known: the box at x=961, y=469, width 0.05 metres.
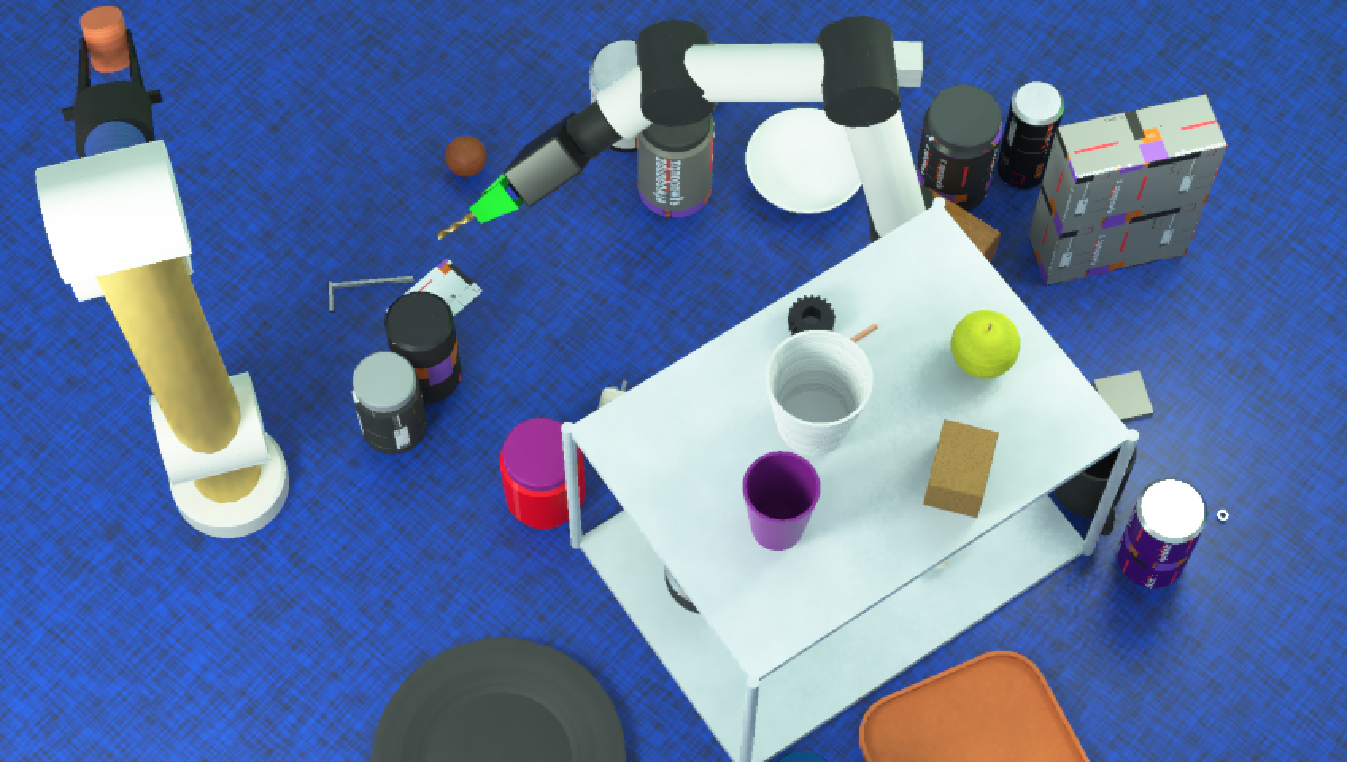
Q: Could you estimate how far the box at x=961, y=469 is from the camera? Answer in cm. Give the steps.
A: Real span = 5.0 cm (your figure)
Endpoints: (935, 462), (987, 475)
Span in pixels = sqrt((987 - 935)**2 + (475 - 462)**2) = 54 px
Focal length ~ 2570 px
Distance from the camera = focal length * real span / span in pixels = 2570 * 5.0 / 54 = 238.0 cm
